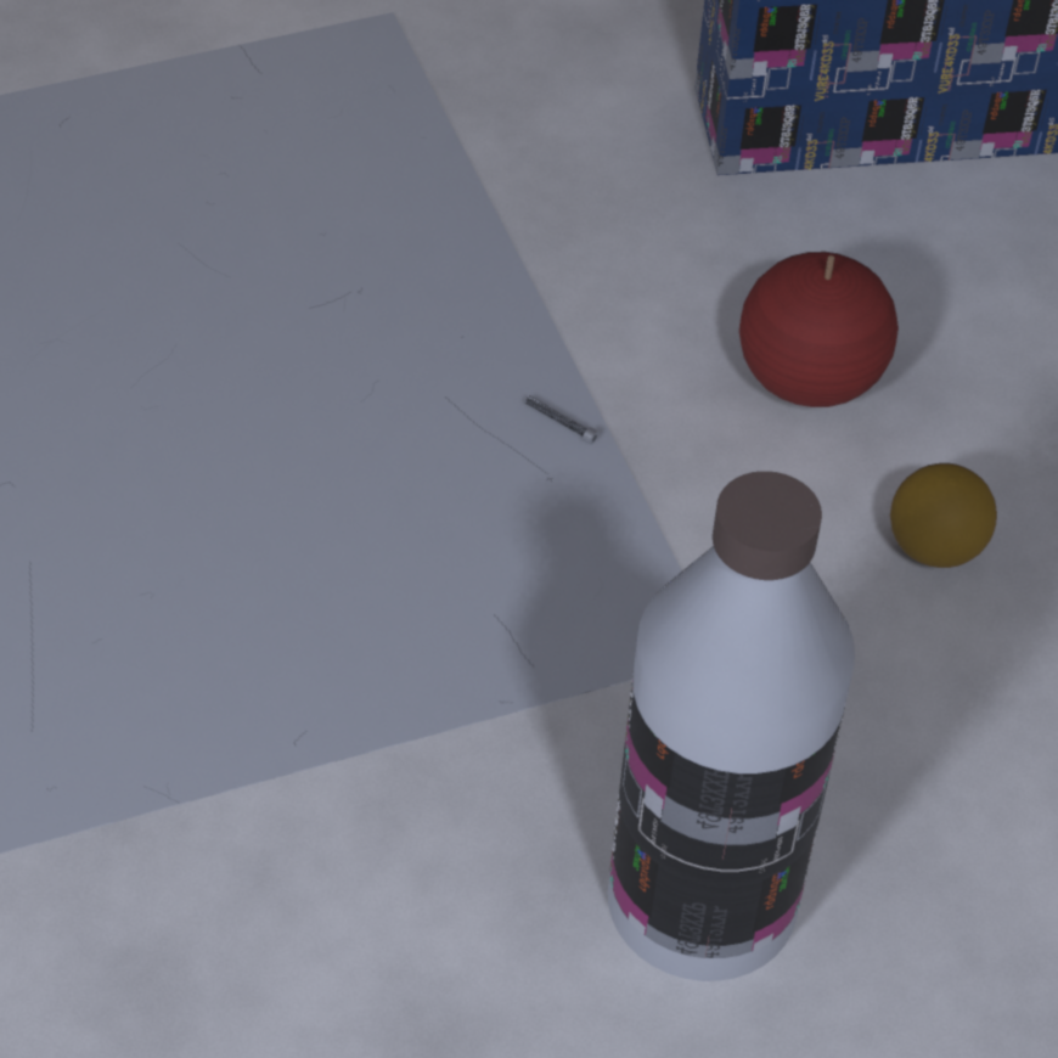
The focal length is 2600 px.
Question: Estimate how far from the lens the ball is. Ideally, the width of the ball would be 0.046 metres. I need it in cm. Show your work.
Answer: True span ~ 3.9 cm
Edges: (890, 515), (996, 515)
Span in the image = 996 - 890 = 106 px
Depth = focal length * true span / span in the image = 2600 * 3.9 / 106 = 95.7 cm
